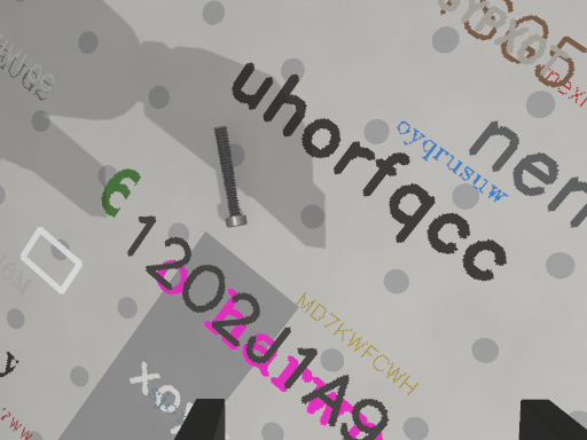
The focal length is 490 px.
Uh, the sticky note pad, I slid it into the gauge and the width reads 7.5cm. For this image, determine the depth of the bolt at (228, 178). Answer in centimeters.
21.2cm

